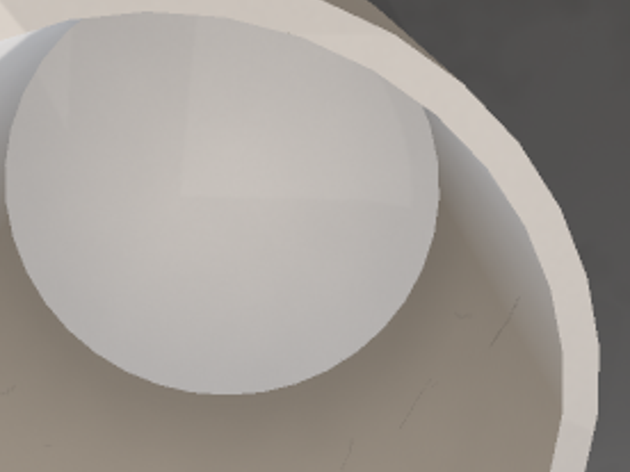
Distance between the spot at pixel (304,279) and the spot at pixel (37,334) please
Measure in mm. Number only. 43
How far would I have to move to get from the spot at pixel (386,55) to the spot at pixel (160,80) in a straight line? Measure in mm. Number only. 78
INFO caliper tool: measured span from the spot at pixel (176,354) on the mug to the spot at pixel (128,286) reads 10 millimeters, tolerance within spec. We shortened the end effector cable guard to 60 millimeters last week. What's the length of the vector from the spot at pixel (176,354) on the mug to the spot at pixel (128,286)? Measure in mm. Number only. 10
